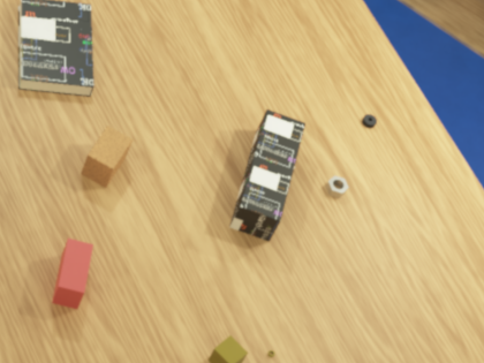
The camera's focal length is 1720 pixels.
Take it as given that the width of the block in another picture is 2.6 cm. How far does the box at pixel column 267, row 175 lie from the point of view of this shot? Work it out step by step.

Real span: about 7.8 cm
Edge pixels: (245, 169), (290, 181)
Span in pixels = sqrt((290 - 245)^2 + (181 - 169)^2) = 47 px
Distance = focal length * real span / span in pixels = 1720 * 7.8 / 47 = 285.4 cm
